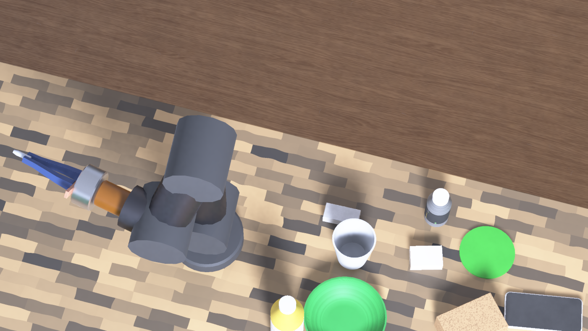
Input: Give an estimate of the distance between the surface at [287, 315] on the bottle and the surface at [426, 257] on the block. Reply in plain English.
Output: From the surface at [287, 315] on the bottle to the surface at [426, 257] on the block it is 0.32 meters.
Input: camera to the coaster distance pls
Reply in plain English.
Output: Along the camera's viewing axis, the coaster is 2.96 meters out.
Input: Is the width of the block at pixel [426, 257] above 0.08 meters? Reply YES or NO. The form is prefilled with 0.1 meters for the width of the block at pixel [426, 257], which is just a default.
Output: NO
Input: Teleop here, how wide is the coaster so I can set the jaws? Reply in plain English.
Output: The coaster measures 0.1 meters across.
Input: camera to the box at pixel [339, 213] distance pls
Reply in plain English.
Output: The scene depth at the box at pixel [339, 213] is 2.97 meters.
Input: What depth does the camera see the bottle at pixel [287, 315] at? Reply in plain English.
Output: The bottle at pixel [287, 315] is at a depth of 2.76 meters.
